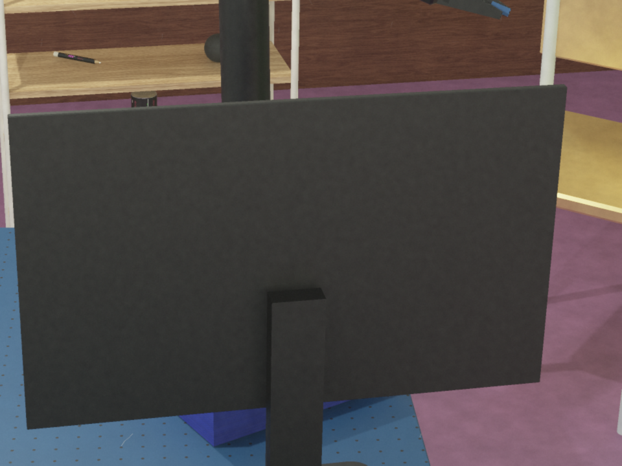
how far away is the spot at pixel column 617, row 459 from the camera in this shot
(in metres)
2.99
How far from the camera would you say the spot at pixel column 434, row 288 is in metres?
1.66
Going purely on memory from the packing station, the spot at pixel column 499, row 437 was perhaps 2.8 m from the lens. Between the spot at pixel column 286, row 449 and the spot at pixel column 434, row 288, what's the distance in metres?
0.23
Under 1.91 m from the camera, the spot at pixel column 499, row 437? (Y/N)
N
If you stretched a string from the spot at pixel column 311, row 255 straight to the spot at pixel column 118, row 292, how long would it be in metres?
0.19
